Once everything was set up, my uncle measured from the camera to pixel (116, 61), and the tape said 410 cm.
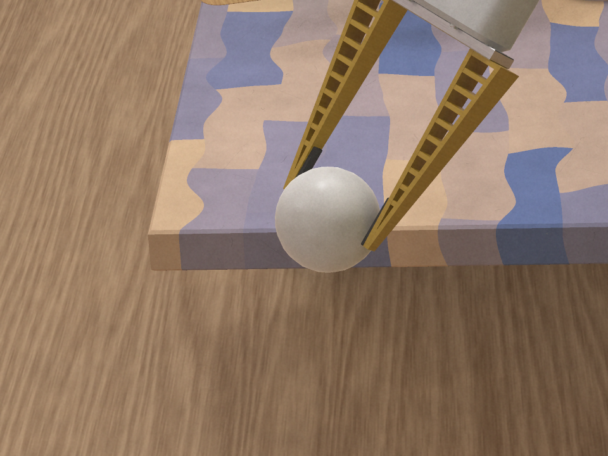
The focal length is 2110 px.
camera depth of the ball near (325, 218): 139.9 cm.
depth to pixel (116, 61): 410 cm.
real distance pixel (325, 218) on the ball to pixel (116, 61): 274.6 cm.
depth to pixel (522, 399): 299.4 cm.
